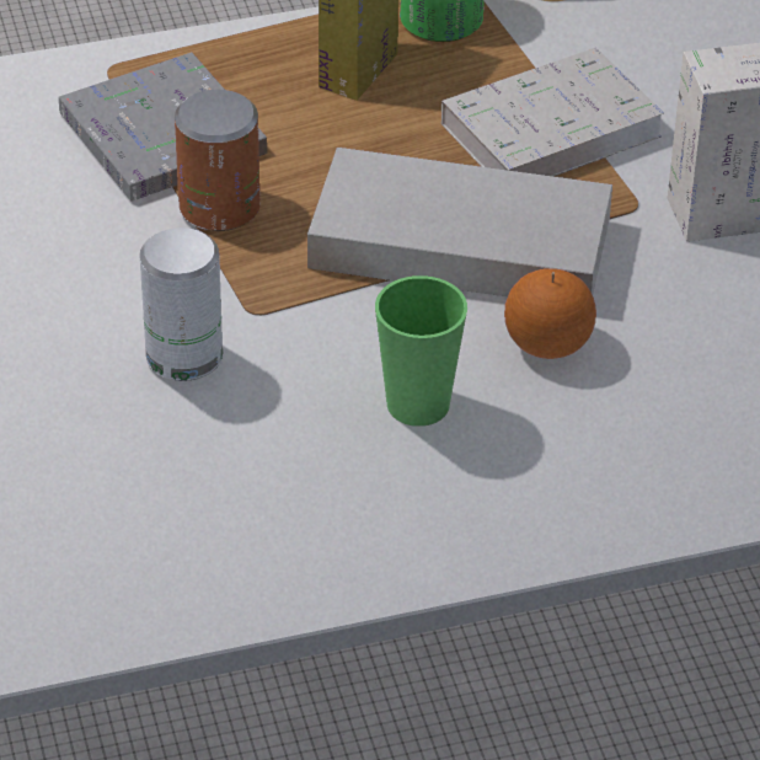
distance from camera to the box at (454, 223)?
2.42 m.
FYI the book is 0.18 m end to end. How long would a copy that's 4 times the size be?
0.72 m.
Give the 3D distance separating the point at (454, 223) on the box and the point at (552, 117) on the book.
0.2 m.
